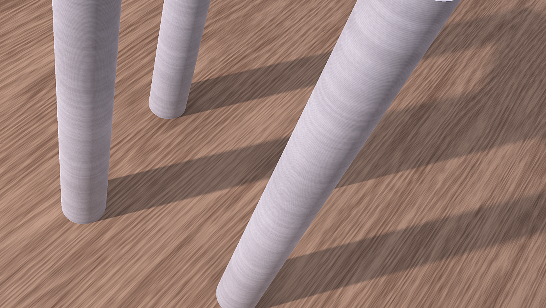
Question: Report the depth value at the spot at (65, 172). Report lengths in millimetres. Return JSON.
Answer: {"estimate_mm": 322}

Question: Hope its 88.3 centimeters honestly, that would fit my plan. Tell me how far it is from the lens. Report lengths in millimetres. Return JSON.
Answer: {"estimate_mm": 322}

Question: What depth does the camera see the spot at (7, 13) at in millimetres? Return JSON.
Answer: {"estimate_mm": 437}

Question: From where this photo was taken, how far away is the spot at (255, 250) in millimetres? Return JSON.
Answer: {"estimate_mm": 292}

